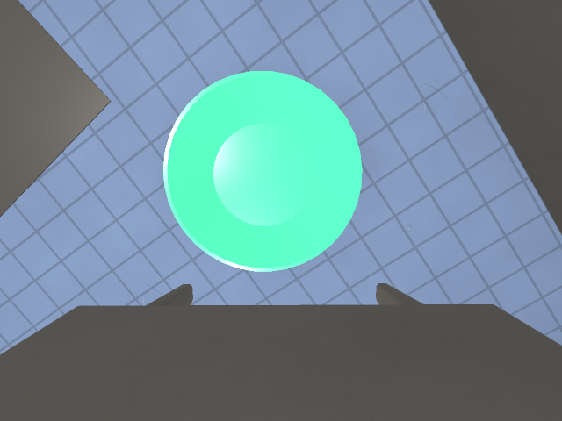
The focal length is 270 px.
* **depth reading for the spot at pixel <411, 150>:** 223 mm.
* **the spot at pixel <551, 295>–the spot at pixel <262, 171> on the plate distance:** 277 mm.
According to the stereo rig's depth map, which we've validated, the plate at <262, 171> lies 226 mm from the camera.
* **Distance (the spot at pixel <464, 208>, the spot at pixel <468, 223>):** 14 mm.
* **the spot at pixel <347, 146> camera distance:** 204 mm.
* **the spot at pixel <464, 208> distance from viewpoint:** 229 mm.
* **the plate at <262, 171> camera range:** 226 mm.
